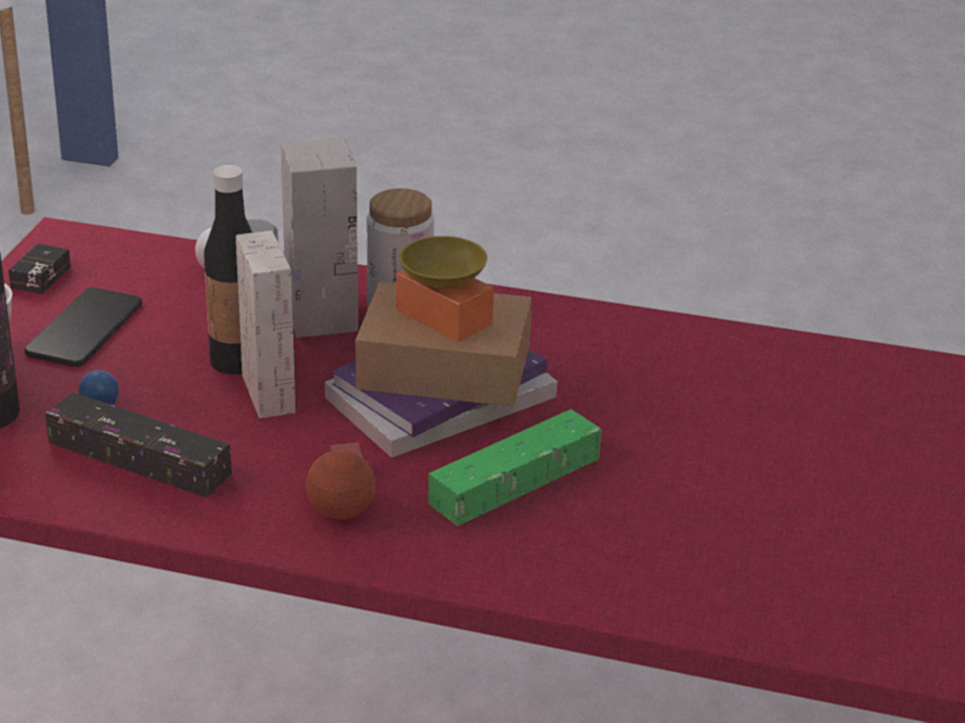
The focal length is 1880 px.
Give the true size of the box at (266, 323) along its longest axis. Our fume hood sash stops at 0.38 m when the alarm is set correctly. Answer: The overall length of the box at (266, 323) works out to 0.19 m.
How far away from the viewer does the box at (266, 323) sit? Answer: The depth of the box at (266, 323) is 1.91 m.
